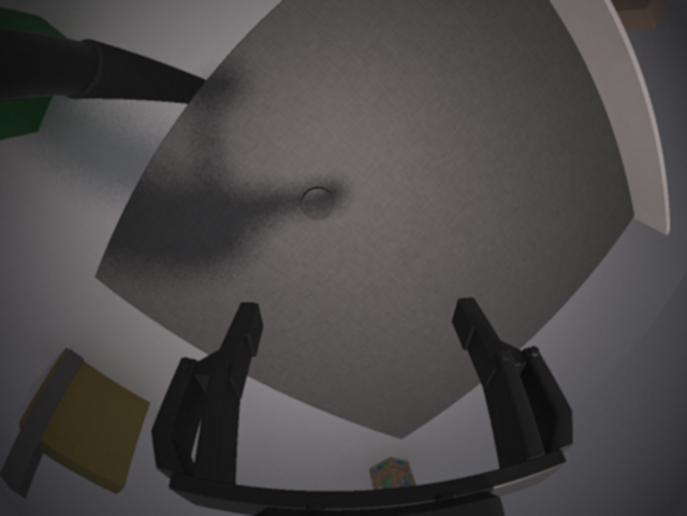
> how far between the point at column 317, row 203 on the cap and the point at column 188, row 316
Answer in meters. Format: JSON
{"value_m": 0.292}
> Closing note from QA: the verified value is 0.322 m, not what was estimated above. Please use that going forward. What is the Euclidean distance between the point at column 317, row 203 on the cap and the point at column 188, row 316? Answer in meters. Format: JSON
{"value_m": 0.322}
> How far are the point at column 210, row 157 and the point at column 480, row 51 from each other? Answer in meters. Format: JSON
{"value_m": 0.457}
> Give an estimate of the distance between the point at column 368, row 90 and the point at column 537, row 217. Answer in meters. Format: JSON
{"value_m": 0.418}
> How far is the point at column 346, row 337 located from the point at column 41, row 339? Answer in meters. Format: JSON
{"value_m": 2.523}
